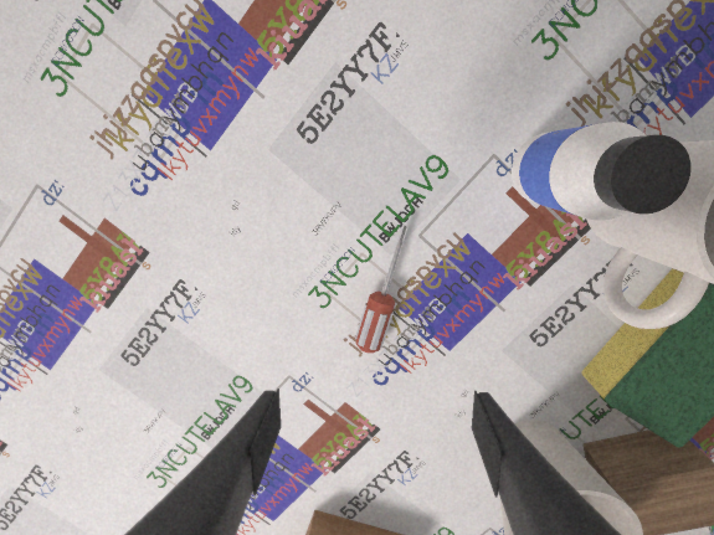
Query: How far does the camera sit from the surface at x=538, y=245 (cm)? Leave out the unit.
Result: 24.9
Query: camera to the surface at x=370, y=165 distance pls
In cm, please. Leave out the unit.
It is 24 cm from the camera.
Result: 24
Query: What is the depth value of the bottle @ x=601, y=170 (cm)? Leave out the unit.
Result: 14.5
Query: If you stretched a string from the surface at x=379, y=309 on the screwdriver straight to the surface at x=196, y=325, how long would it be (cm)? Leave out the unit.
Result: 13.4
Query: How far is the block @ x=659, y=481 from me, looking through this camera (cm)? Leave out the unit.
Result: 23.9
